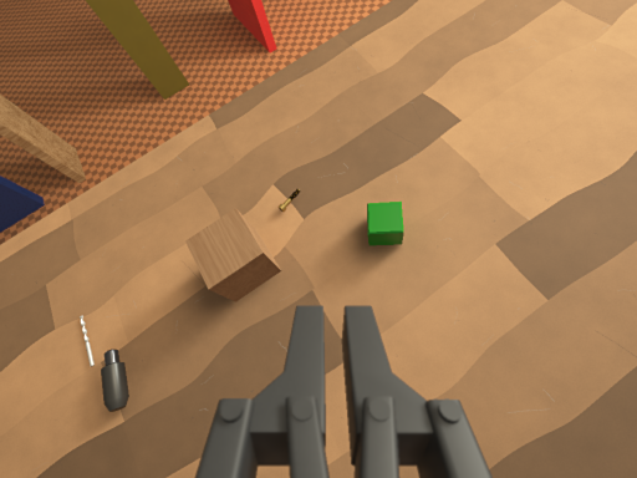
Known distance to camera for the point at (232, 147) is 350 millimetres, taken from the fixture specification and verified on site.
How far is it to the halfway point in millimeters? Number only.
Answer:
175
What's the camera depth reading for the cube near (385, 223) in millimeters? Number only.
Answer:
252
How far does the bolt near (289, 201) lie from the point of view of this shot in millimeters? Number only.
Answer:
303
